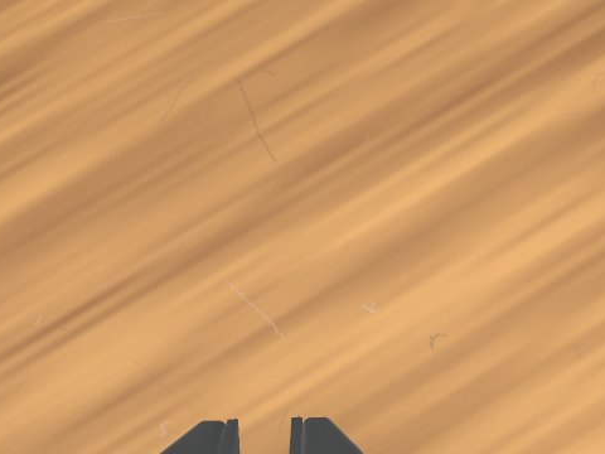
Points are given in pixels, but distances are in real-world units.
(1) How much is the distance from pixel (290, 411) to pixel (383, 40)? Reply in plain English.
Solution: About 0.088 m.
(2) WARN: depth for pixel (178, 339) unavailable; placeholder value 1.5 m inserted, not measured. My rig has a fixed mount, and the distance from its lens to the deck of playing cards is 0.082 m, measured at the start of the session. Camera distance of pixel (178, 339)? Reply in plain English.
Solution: Its depth is about 0.116 m.
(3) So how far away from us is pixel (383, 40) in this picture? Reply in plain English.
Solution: That's 0.125 m.
